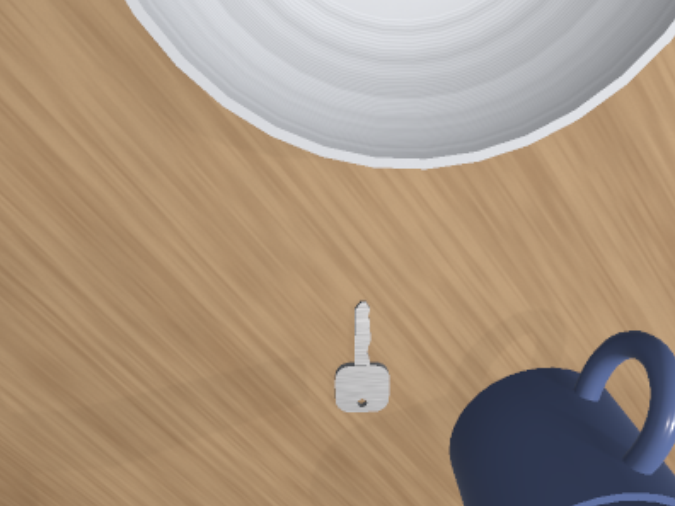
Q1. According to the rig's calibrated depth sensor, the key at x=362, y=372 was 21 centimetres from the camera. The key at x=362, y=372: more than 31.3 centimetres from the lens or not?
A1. No

